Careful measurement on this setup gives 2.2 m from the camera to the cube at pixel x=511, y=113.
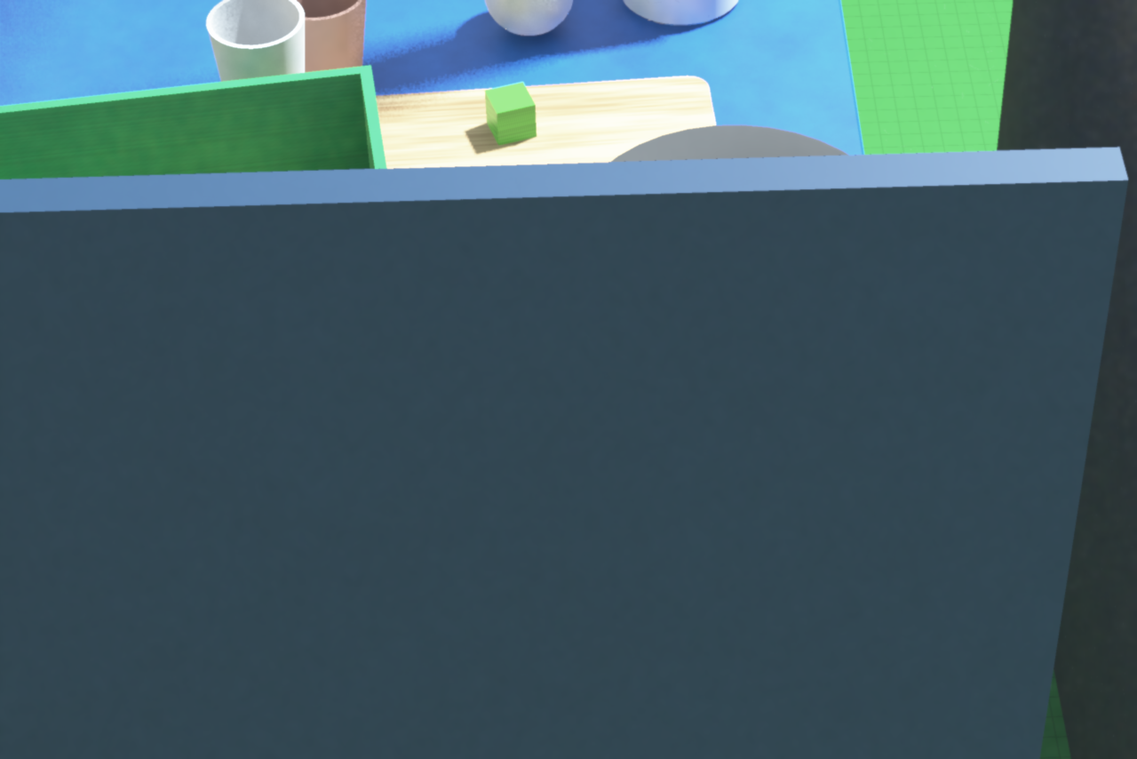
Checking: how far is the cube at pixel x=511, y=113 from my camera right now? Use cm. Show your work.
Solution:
Distance = 220.0 cm, as given
Answer: 220.0 cm
